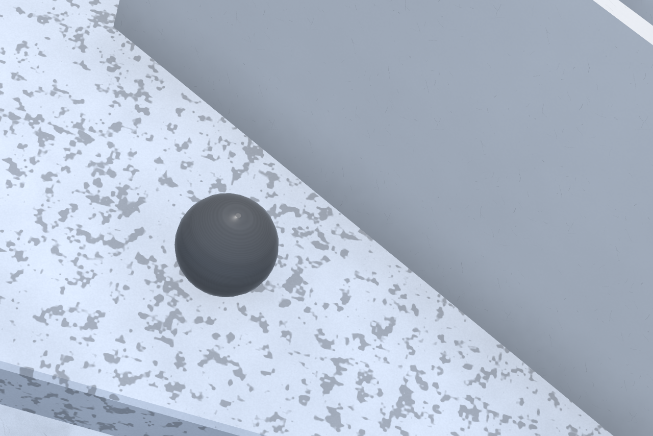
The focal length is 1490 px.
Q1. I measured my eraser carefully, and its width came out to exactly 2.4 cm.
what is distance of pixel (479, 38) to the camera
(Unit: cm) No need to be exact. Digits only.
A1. 52

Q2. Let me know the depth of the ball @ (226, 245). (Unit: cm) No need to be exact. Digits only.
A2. 55

